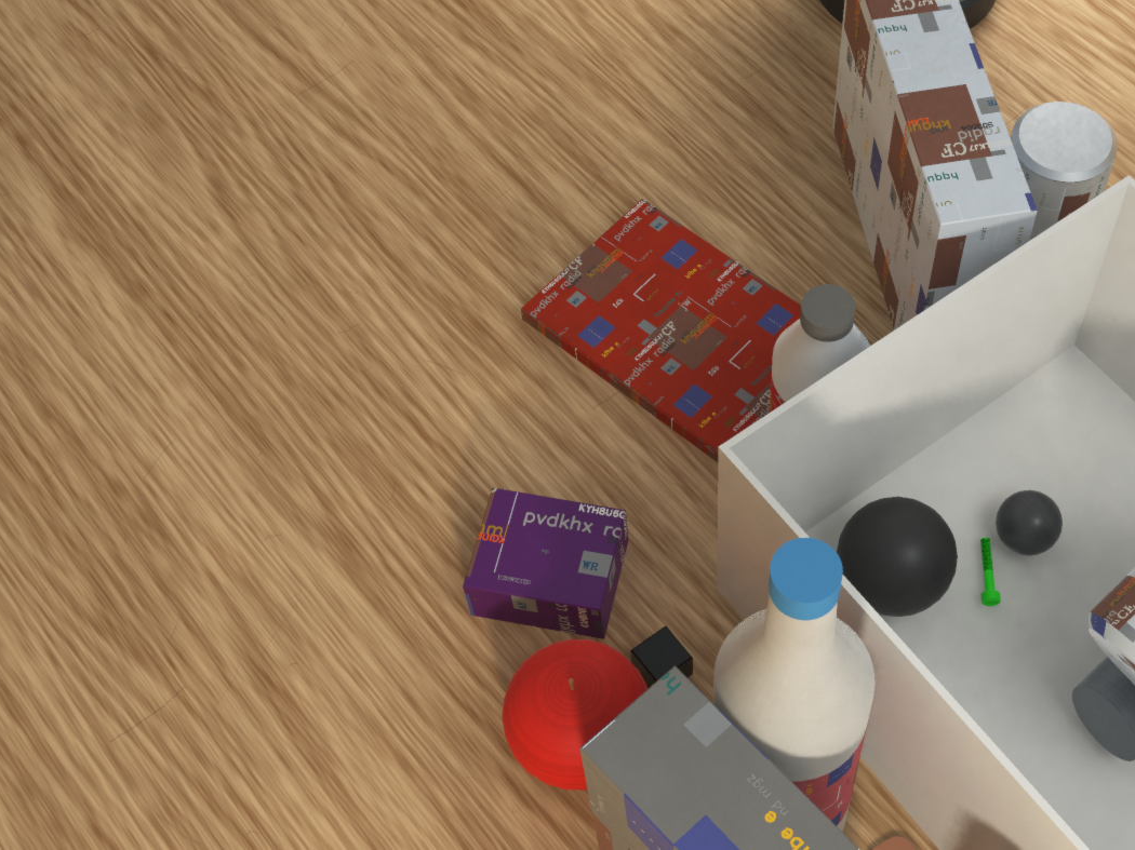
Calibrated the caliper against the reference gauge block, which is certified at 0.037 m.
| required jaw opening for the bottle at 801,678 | 0.074 m |
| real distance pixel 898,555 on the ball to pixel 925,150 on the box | 0.238 m |
